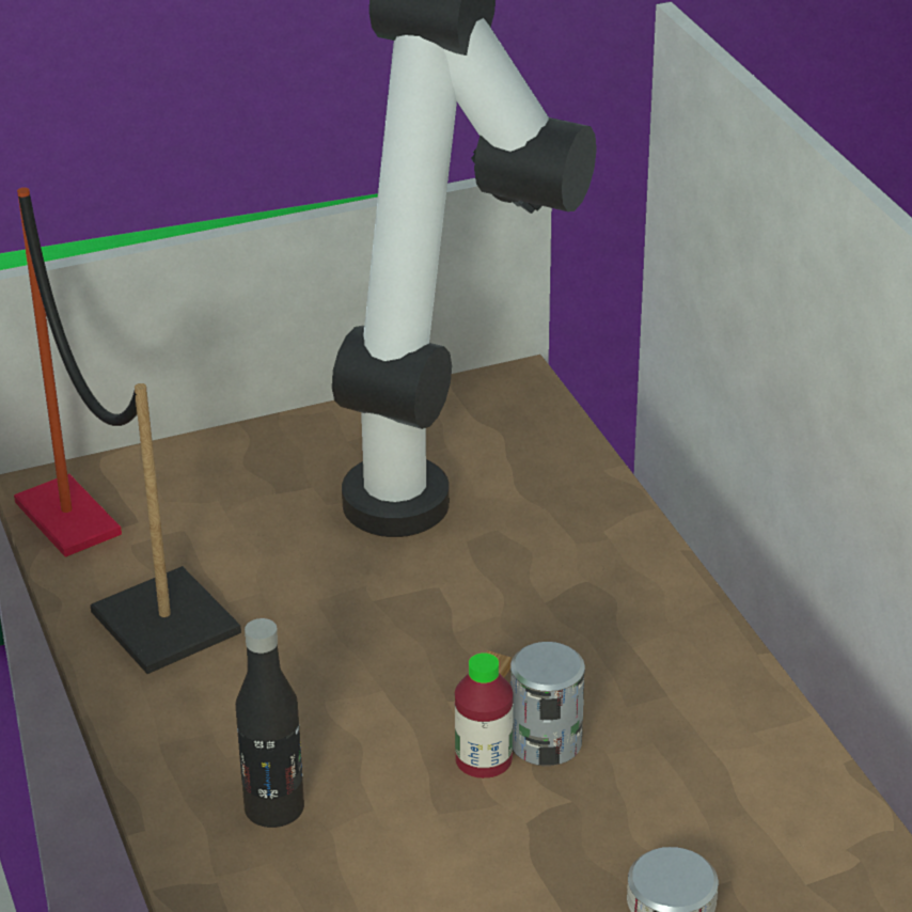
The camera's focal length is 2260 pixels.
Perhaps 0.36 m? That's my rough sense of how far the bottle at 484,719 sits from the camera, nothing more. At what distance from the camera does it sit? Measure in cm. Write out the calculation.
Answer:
Real size ≈ 5.6 cm
Edge pixels: (455, 715), (512, 715)
Apparent size = 512 - 455 = 57 px
Distance from the camera = focal length * real size / apparent size = 2260 * 5.6 / 57 = 222.0 cm
